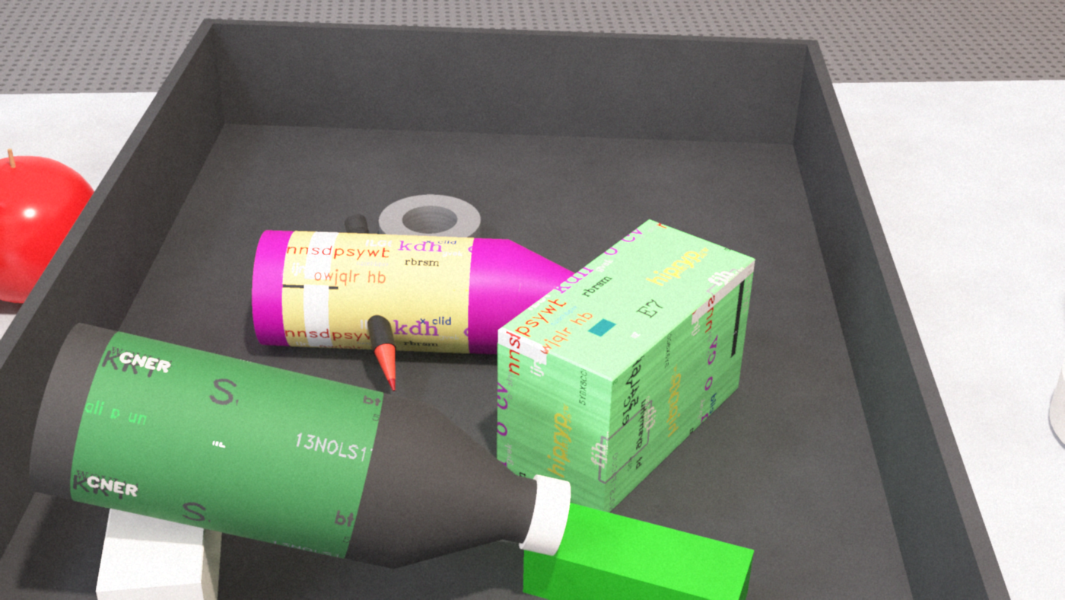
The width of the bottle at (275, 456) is 64 mm.
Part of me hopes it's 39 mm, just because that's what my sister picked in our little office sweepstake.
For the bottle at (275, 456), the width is 64 mm.
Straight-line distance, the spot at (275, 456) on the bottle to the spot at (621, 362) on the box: 153 mm.
